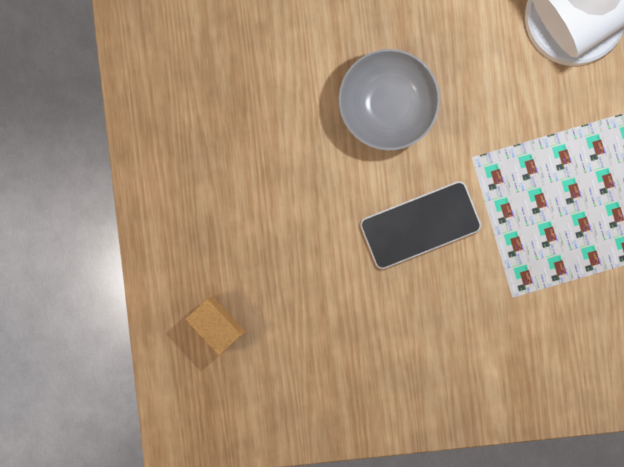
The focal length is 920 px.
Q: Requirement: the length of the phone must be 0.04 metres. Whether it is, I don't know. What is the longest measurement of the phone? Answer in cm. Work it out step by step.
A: Depth: about 130.6 cm
Edges: (368, 246), (472, 204)
Span in pixels = sqrt((472 - 368)^2 + (246 - 204)^2) = 112 px
Physical span = depth * span in pixels / focal length = 130.6 * 112 / 920 = 15.9 cm
